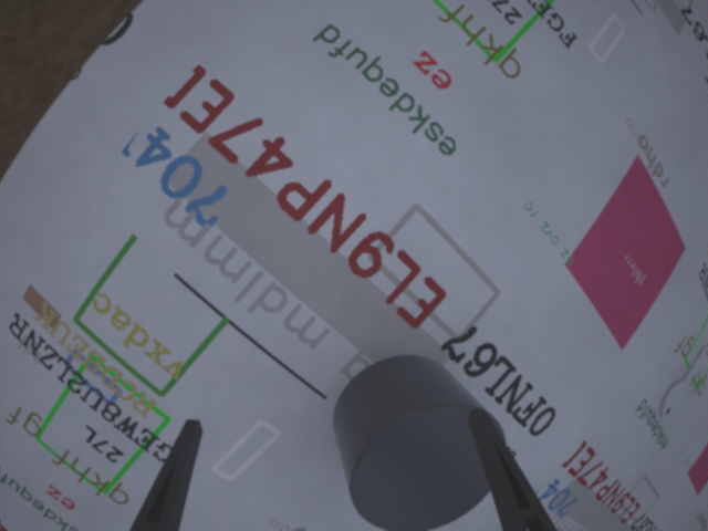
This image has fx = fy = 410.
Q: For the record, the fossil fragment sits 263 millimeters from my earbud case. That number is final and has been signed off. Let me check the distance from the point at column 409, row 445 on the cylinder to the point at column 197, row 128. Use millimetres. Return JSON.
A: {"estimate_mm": 113}
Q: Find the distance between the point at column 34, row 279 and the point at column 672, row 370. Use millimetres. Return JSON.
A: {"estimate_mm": 302}
